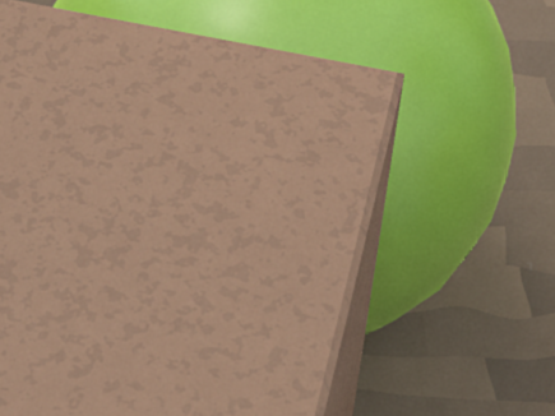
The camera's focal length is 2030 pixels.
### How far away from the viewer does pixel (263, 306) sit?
Roughly 0.203 m from the viewpoint.

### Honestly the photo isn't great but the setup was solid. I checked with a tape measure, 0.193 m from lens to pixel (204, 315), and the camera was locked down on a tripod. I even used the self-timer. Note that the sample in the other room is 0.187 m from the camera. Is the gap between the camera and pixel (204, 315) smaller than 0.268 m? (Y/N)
Y

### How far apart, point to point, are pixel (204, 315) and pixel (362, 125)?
It comes to 0.03 m.

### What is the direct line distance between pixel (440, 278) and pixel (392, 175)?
0.024 m

